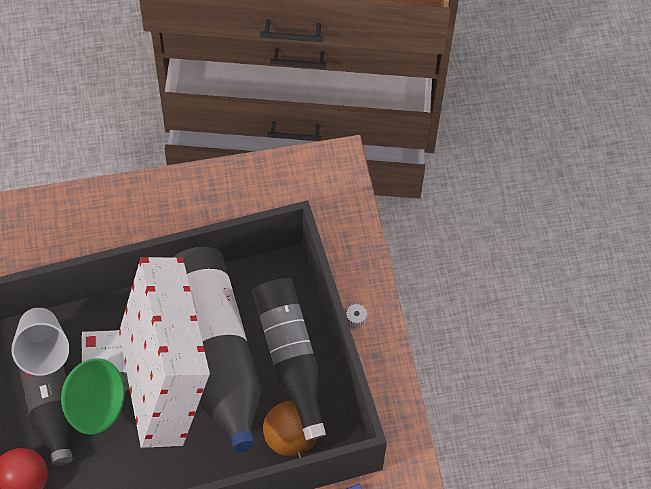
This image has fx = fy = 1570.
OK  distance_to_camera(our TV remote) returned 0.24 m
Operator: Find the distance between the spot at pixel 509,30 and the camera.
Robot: Roughly 3.49 m.
